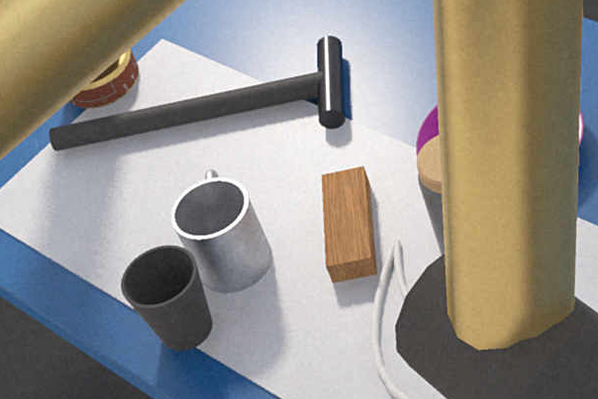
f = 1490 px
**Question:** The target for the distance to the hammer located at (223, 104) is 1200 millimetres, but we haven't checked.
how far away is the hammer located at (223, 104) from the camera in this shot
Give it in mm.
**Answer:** The depth is 1504 millimetres.

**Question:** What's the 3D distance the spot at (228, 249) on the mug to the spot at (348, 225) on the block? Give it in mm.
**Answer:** It's about 112 millimetres.

